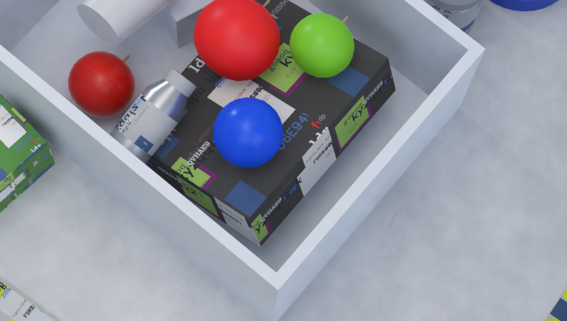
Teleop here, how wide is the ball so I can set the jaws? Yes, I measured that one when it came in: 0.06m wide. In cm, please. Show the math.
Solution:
Physical span = 6.0 cm (your figure)
So the width is 6.0 cm.
